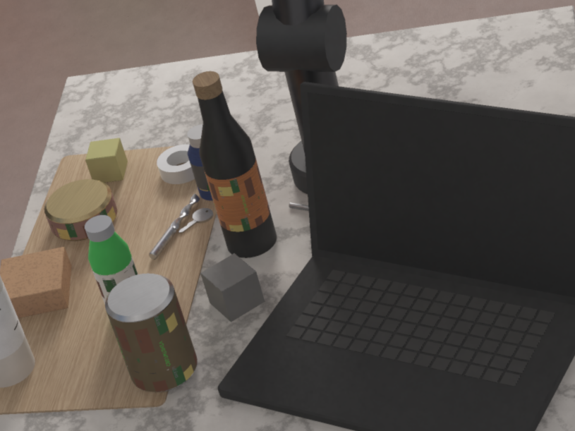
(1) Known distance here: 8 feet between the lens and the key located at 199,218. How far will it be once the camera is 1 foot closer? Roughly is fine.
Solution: 7 feet.
